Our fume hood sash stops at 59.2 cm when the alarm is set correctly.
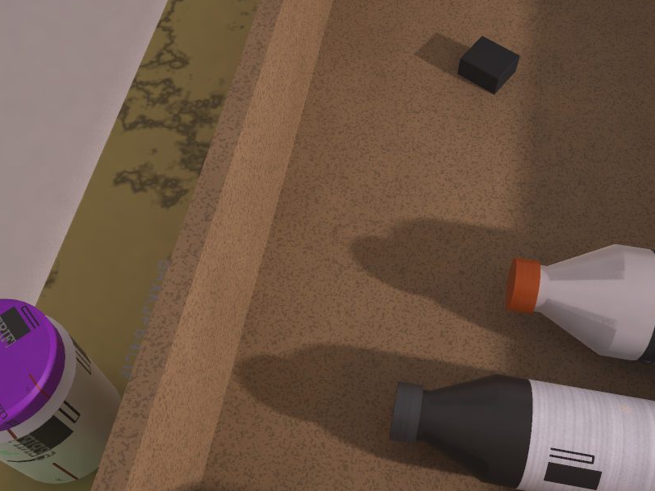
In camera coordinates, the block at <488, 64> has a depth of 50.1 cm.
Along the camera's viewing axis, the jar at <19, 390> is 30.1 cm out.
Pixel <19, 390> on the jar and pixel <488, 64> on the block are 36.4 cm apart.
